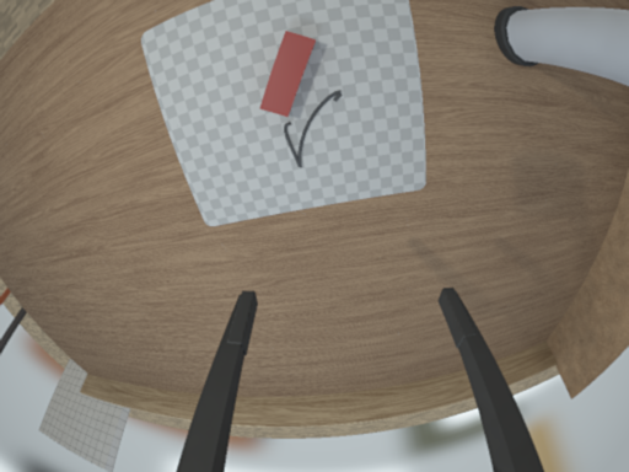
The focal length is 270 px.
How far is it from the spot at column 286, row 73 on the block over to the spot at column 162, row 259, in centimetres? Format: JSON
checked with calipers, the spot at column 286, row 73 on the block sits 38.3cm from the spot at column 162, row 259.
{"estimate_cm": 38.3}
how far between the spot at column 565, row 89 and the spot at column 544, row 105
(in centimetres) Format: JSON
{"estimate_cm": 6.3}
